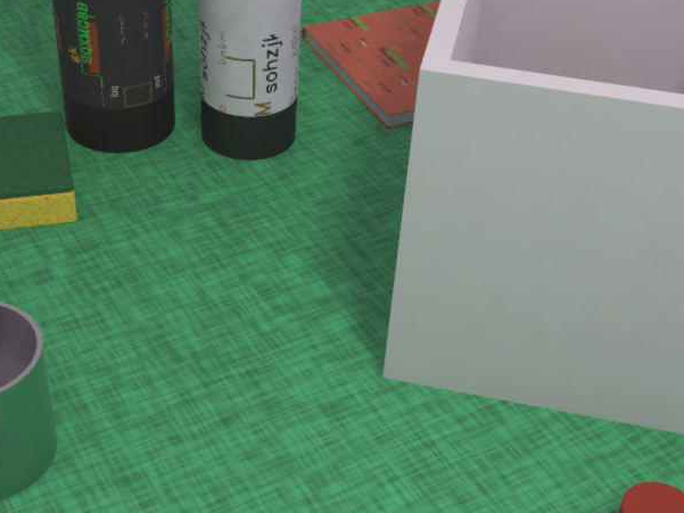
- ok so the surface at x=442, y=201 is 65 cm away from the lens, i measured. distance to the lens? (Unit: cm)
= 65
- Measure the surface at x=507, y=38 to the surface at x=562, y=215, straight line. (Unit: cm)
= 29.4
